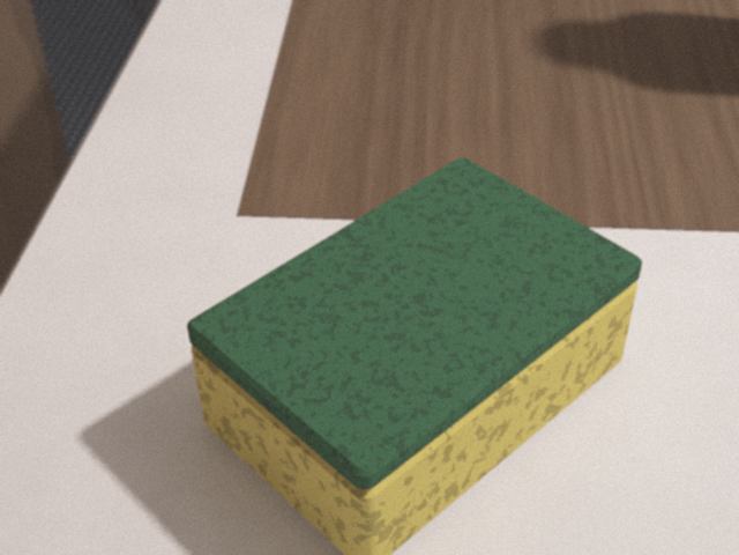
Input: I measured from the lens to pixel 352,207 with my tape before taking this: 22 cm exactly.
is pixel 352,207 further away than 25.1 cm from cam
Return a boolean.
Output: False
